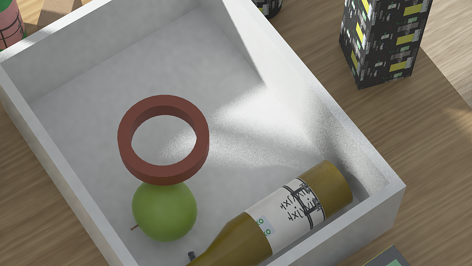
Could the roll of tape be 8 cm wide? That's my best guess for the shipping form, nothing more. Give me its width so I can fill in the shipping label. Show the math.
Depth: about 120.2 cm
Endpoints: (117, 140), (209, 140)
Span in pixels = 209 - 117 = 92 px
Focal length: about 1070 px
True span = depth * span in pixels / focal length = 120.2 * 92 / 1070 = 10.3 cm
